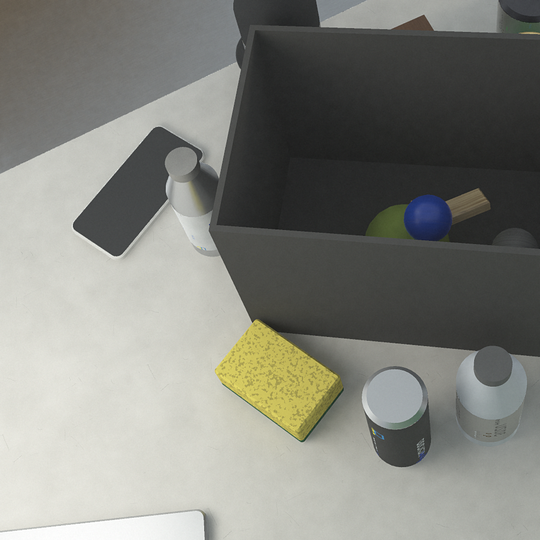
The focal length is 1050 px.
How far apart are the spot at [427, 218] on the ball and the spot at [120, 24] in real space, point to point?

1442 mm.

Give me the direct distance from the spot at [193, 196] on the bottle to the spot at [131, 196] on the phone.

158 mm.

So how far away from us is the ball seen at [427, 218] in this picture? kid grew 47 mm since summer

907 mm.

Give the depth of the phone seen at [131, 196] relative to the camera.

1105 mm.

